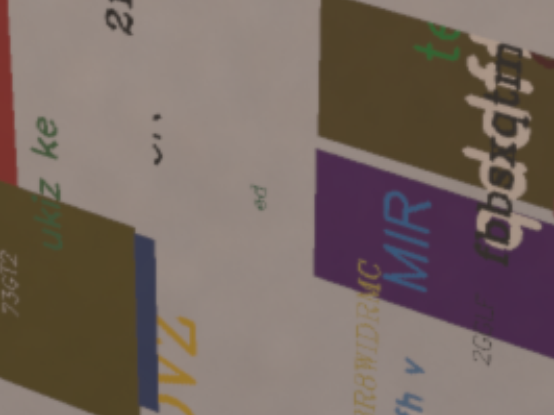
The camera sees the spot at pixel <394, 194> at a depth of 24.9 cm.
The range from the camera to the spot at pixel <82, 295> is 28.1 cm.
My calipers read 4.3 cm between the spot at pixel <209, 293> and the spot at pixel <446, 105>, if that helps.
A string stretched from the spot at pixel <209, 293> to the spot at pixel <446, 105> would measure 4.3 cm.
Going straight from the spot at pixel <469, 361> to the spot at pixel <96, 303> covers 4.8 cm.
